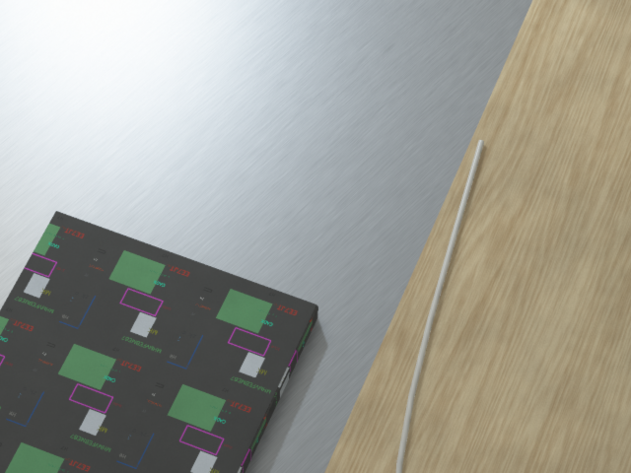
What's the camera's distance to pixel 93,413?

1207 mm

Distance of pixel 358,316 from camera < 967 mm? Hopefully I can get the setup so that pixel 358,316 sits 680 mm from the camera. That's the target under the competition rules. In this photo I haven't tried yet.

nope

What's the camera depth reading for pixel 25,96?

1337 mm

